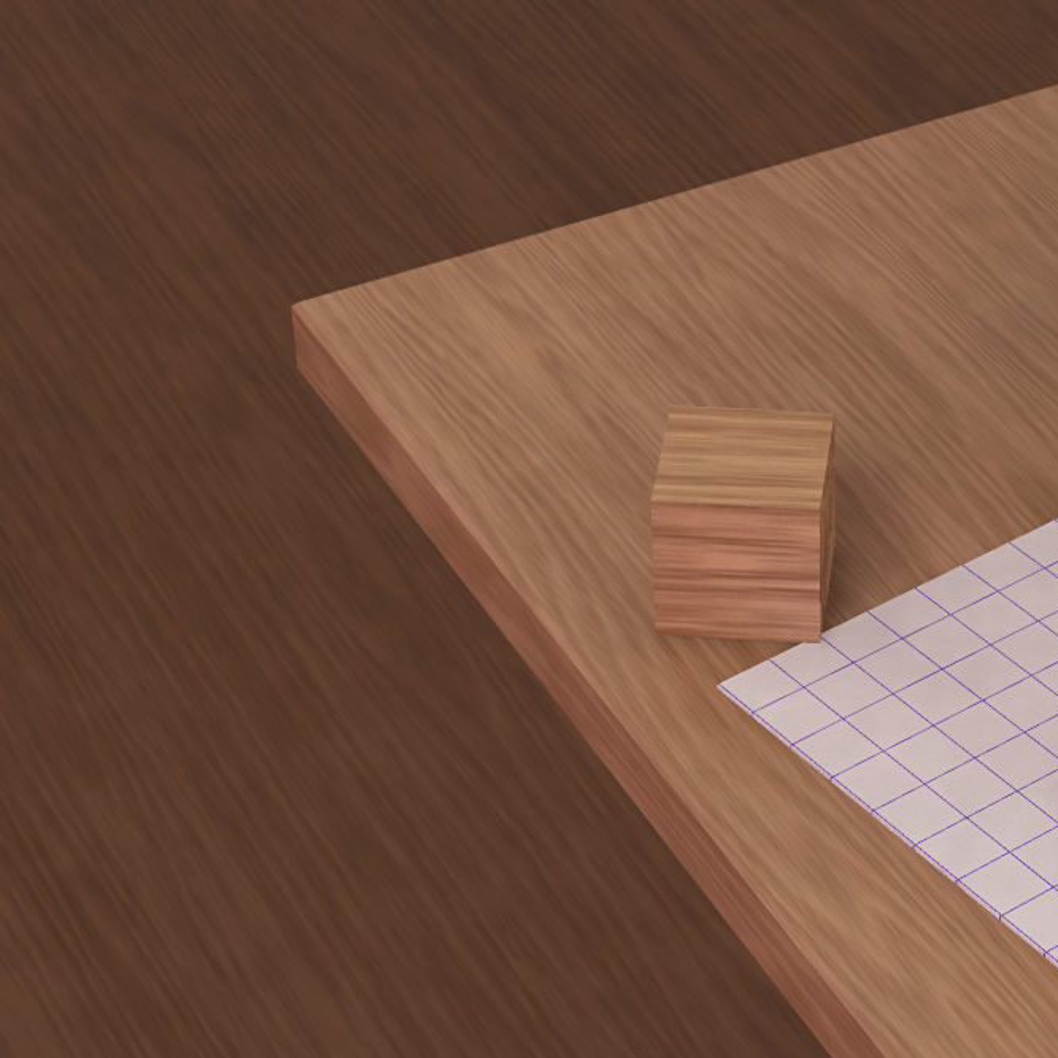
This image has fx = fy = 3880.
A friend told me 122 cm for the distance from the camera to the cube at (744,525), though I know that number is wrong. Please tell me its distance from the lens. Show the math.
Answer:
Physical span ≈ 5.3 cm
Edge pixels: (652, 519), (833, 528)
Span in pixels = √((833 − 652)² + (528 − 519)²) = 181 px
Distance from the camera = focal length × physical span ÷ span in pixels = 3880 × 5.3 ÷ 181 = 113.6 cm
